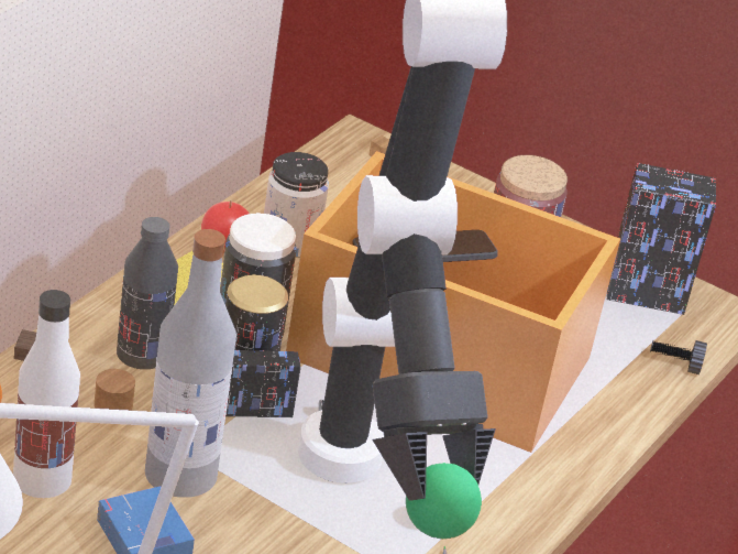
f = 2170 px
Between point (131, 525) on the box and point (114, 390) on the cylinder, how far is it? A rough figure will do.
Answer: They're about 0.2 m apart.
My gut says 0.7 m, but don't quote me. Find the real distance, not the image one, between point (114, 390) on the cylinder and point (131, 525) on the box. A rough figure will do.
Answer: approx 0.2 m
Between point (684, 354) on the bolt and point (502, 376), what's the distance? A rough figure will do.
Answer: Approximately 0.3 m.
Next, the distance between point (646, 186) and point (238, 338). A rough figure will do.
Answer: Looks like 0.5 m.
